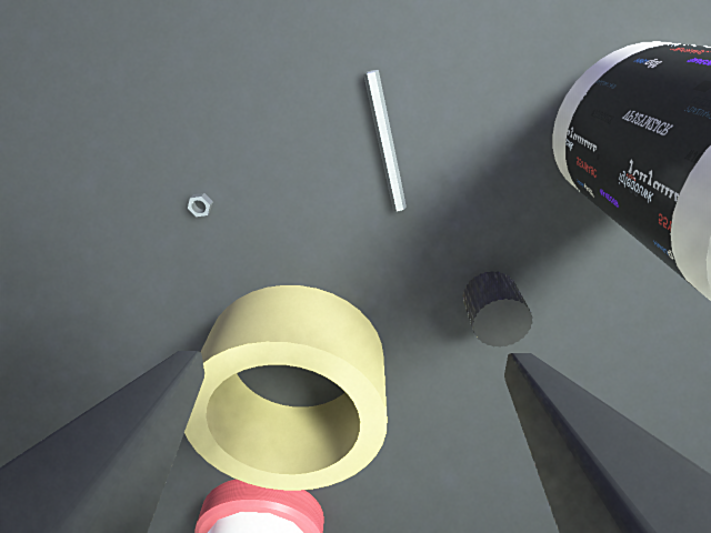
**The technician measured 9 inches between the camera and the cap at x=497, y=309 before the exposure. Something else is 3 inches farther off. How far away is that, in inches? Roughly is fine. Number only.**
12

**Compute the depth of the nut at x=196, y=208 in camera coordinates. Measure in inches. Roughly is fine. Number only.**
9

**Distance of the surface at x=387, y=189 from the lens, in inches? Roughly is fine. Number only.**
9

